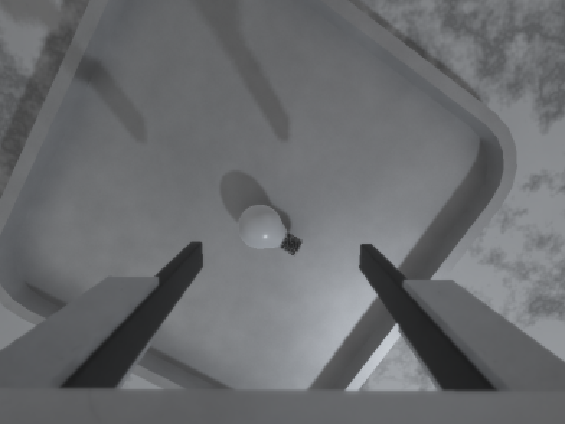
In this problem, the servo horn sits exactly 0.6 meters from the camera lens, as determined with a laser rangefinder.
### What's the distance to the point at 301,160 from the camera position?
It's roughly 0.204 meters from the lens.

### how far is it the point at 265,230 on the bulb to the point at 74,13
It comes to 0.164 meters.

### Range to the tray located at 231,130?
About 0.2 meters.

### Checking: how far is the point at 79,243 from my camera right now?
It's roughly 0.21 meters from the lens.

